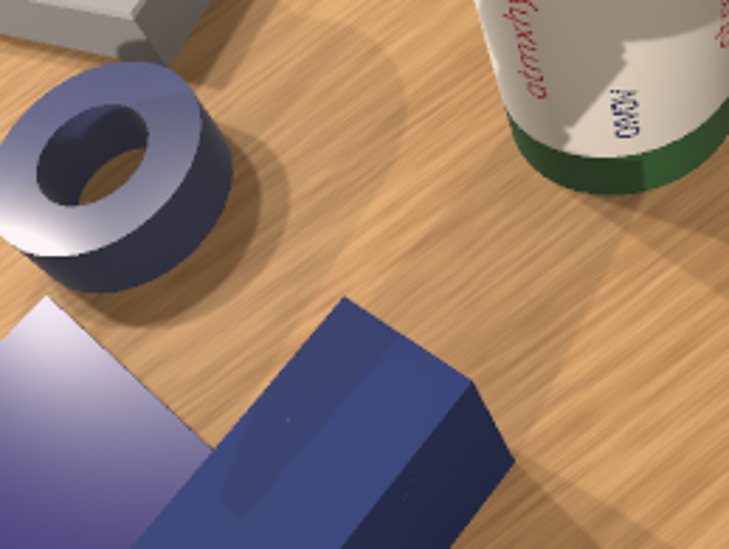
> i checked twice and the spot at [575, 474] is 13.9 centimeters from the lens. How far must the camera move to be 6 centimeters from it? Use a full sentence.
That would be 7.9 centimeters.
